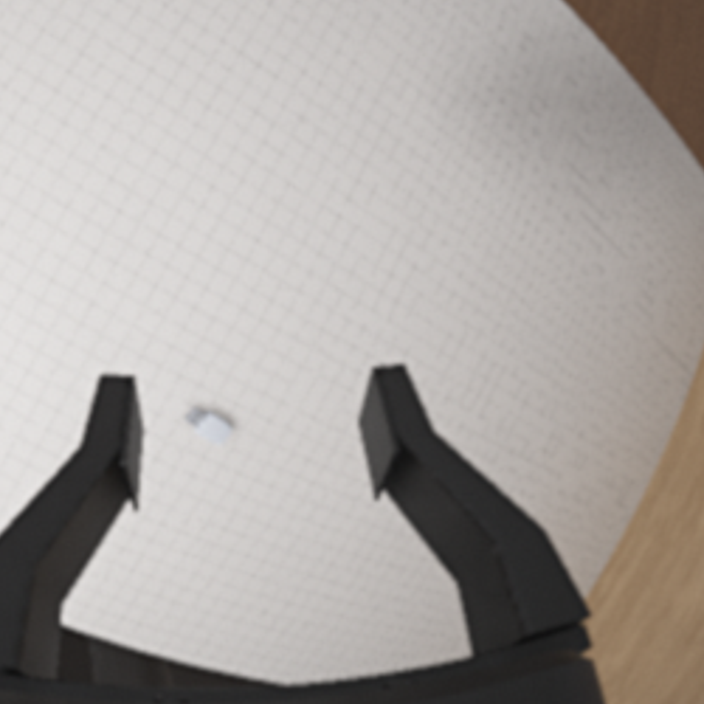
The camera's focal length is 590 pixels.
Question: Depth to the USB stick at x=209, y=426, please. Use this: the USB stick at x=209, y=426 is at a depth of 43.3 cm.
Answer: 43.3 cm

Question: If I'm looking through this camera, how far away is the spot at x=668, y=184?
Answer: 66.4 cm

